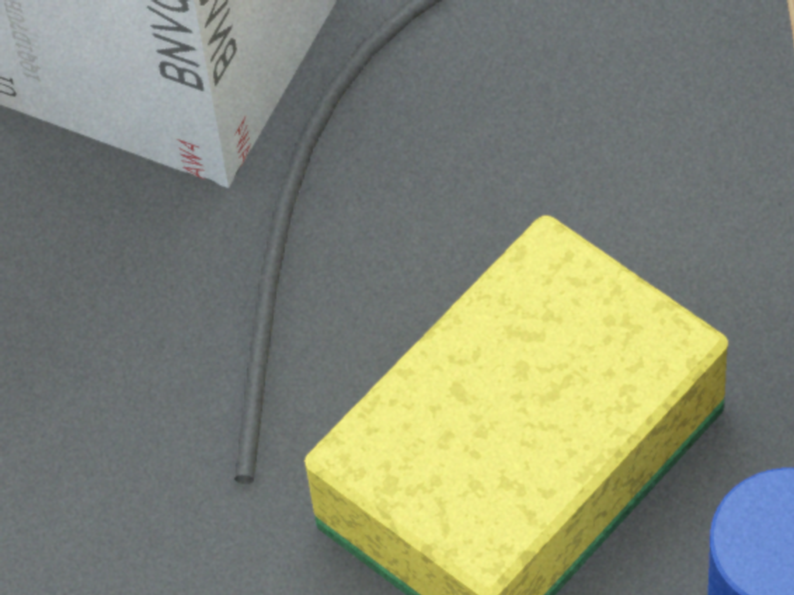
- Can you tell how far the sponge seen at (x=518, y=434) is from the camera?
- About 83.8 cm.
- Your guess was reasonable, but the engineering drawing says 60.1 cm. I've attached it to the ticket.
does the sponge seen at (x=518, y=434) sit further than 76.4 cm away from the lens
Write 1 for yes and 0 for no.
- 0
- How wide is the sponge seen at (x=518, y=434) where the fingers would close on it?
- 4.8 cm wide.
